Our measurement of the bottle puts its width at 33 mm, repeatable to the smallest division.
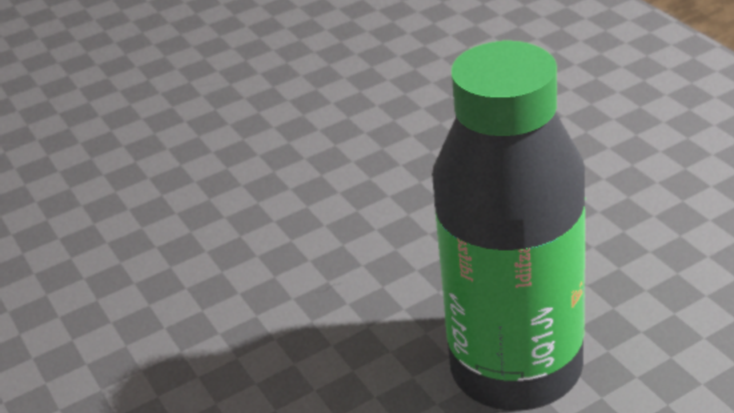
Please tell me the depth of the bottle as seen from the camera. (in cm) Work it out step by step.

True size ≈ 3.3 cm (given)
Opposite edges: (437, 225), (584, 225)
Size in pixels = 584 - 437 = 147 px
Focal length ≈ 1160 px
Depth = focal length * true size / size in pixels = 1160 * 3.3 / 147 = 26.0 cm
